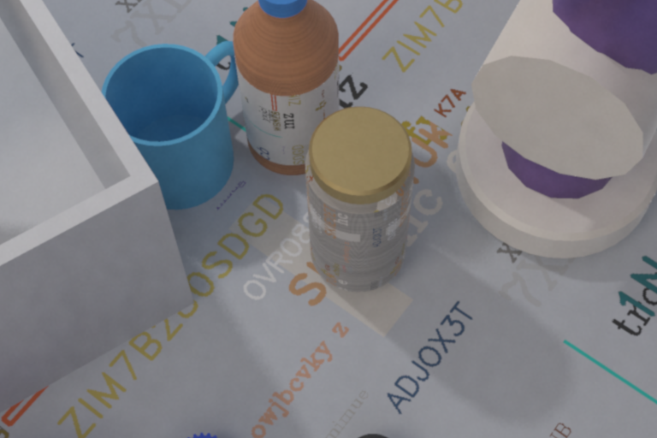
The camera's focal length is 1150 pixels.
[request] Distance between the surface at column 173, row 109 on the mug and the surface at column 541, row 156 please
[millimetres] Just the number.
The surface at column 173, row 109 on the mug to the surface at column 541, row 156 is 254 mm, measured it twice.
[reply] 254
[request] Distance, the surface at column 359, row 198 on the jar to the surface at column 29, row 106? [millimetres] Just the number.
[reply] 283
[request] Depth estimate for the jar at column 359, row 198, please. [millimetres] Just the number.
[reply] 599
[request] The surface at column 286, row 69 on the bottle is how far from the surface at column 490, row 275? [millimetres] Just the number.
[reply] 184
